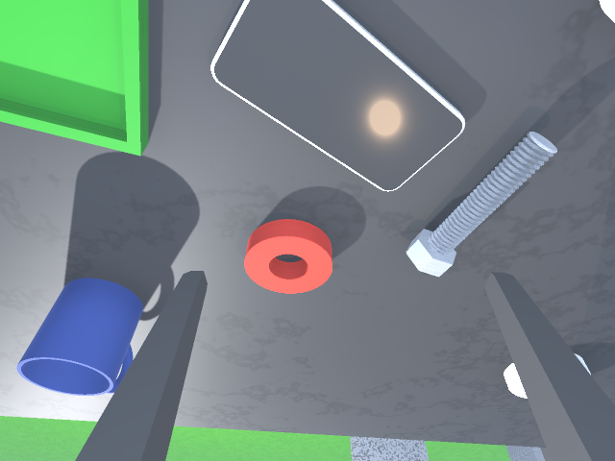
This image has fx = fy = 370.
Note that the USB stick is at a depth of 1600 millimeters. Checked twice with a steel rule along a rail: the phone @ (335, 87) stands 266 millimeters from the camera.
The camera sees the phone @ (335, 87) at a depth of 266 millimeters.
